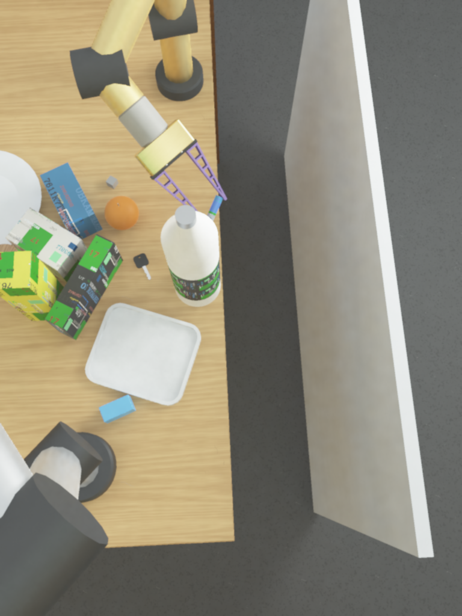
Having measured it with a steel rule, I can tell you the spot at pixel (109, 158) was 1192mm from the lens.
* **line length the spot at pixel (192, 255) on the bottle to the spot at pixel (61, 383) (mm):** 385
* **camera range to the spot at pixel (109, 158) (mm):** 1192
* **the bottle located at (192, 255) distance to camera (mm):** 870
